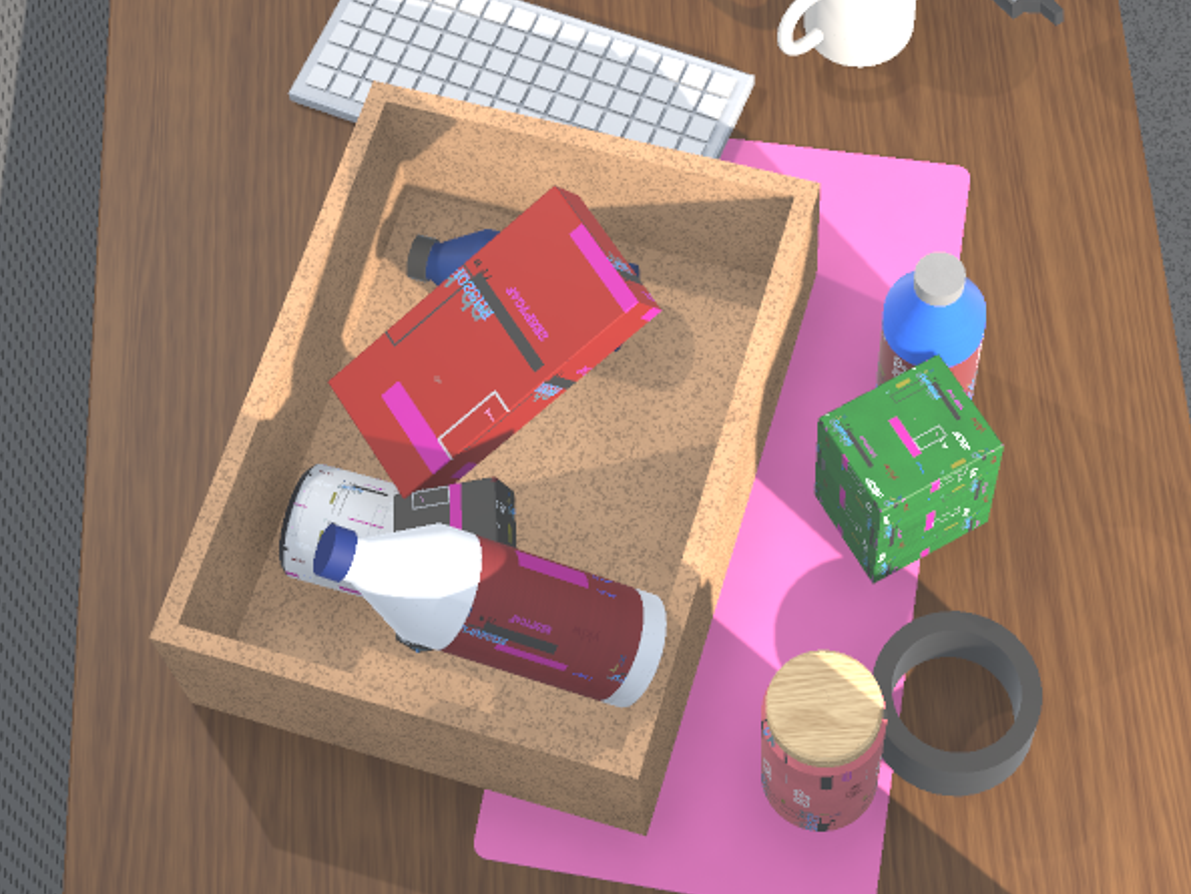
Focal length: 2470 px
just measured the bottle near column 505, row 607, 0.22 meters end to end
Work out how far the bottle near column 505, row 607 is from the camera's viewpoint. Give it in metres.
Seen from the camera, the bottle near column 505, row 607 lies at a depth of 1.45 m.
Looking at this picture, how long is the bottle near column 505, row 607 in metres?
The true length of the bottle near column 505, row 607, not its pixel size, is 0.22 m.
